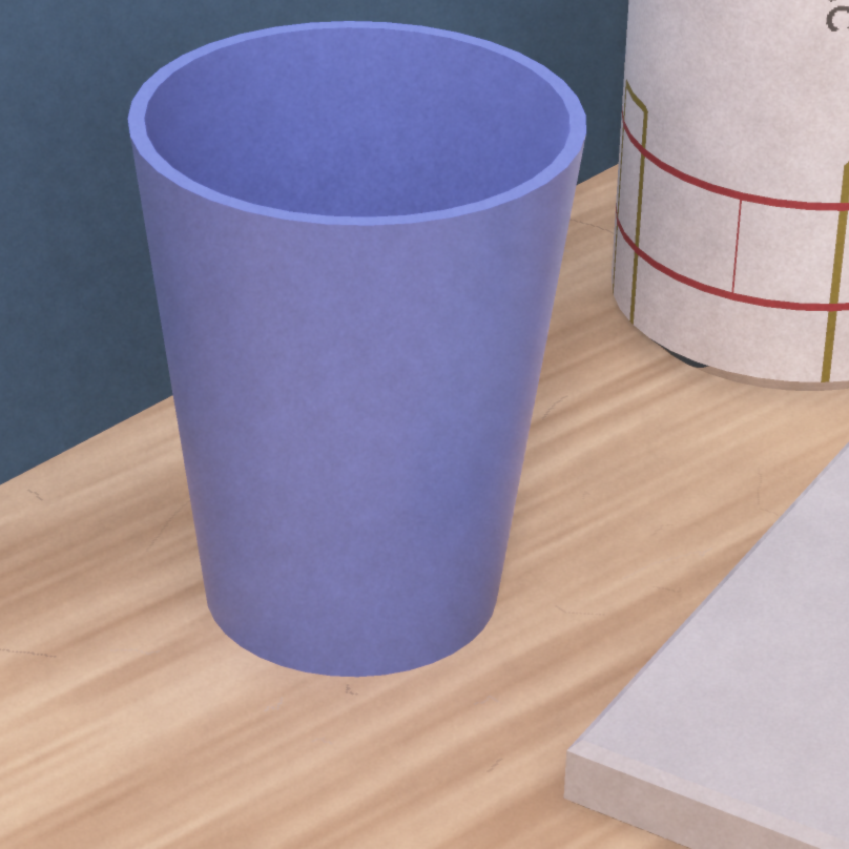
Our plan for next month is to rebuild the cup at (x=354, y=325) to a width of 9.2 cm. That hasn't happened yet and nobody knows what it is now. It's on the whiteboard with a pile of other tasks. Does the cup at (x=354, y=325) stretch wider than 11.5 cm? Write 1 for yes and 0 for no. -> 0
